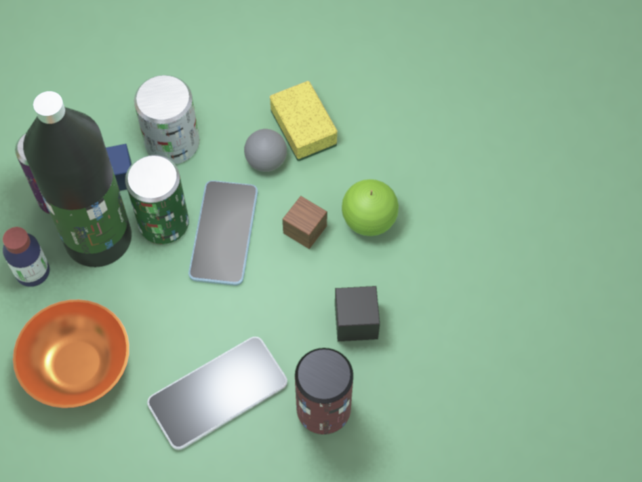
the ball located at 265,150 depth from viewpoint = 1.5 m
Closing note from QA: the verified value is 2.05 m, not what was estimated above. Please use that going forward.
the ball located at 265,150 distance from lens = 2.05 m
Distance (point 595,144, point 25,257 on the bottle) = 1.04 m
